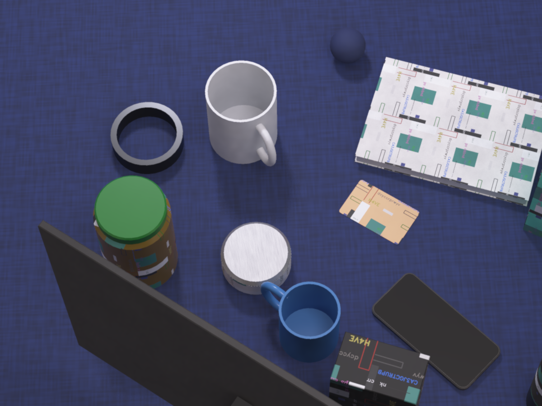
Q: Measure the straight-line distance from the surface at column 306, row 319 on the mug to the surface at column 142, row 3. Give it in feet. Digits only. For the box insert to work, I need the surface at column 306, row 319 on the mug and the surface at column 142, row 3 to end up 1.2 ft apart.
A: 1.7
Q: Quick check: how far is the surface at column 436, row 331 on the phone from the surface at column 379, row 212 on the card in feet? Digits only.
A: 0.6
